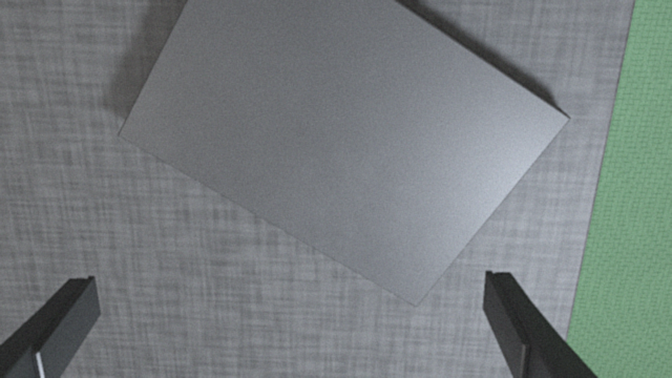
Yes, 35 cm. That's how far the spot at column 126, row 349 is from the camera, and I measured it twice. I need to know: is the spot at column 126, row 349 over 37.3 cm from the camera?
No.
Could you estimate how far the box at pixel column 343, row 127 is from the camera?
27.5 cm.
